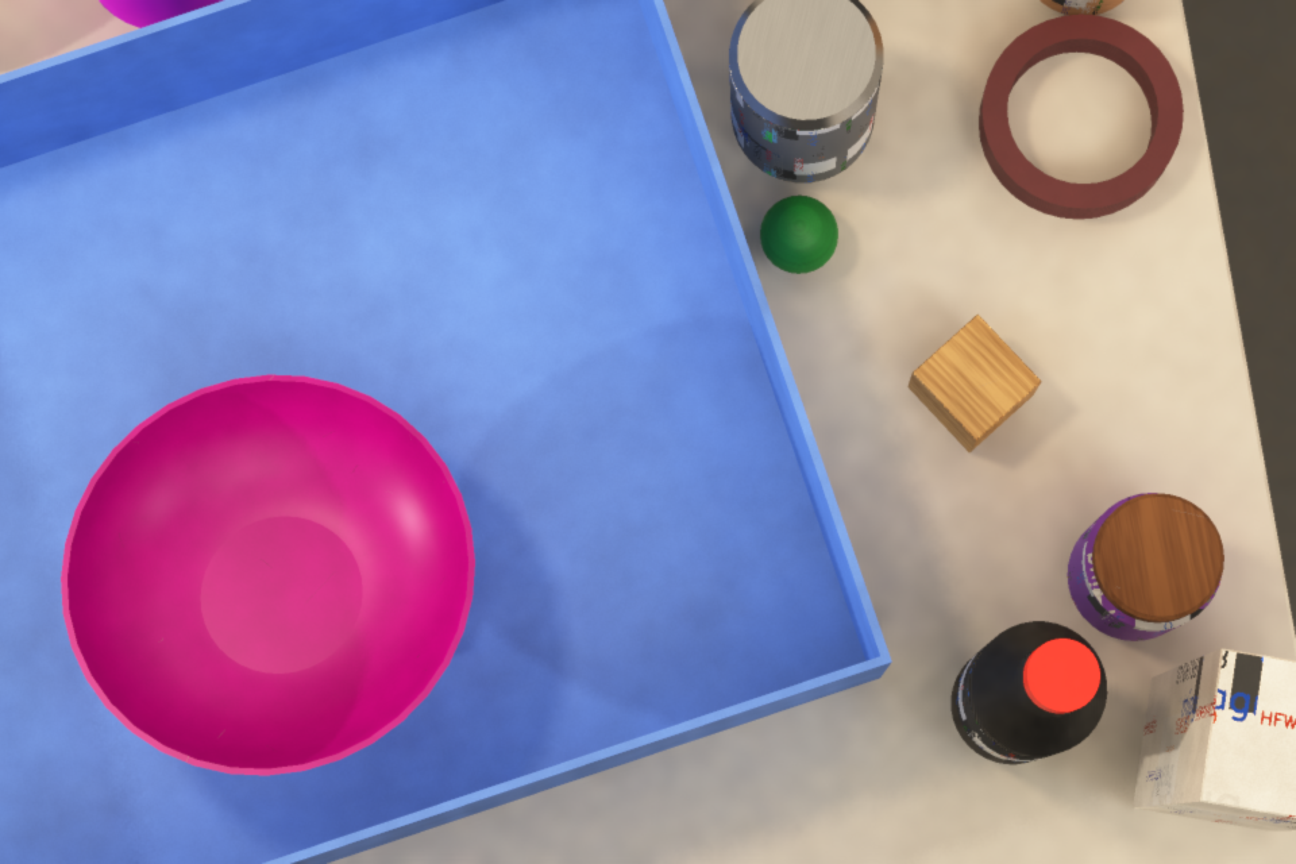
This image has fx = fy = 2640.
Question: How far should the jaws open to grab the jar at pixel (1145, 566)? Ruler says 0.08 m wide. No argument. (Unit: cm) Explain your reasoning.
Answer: Actual size = 8.0 cm (your figure)
There's nothing to calculate: the width is 8.0 cm.
